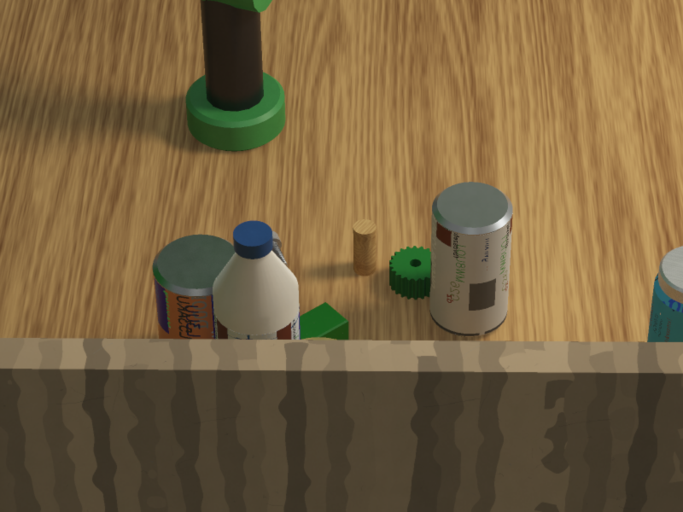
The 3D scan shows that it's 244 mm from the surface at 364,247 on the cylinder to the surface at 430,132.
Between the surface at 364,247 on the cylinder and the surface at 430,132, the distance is 244 mm.
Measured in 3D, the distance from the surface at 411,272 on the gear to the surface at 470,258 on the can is 119 mm.
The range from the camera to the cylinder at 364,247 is 2118 mm.
